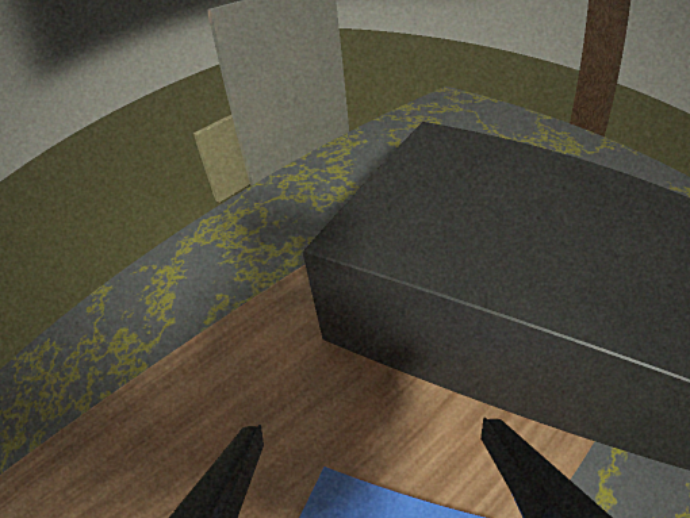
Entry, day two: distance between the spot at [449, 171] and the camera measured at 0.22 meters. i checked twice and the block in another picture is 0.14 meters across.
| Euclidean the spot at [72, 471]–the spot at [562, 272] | 0.29 meters |
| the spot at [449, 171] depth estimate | 0.22 meters |
